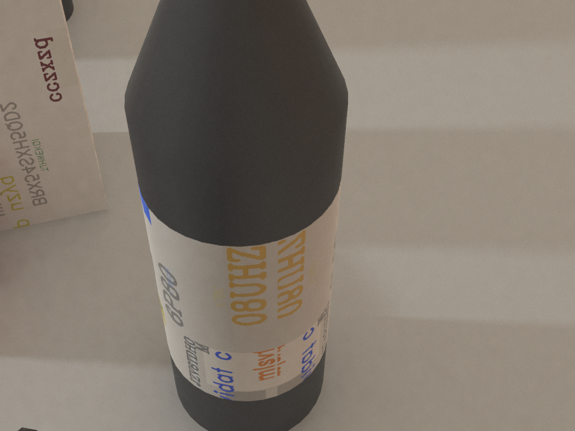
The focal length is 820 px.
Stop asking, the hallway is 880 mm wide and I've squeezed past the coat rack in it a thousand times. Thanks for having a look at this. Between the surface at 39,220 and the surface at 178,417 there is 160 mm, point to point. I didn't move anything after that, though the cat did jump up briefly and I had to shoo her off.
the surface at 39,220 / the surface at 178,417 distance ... 160 mm
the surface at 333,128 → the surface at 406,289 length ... 215 mm
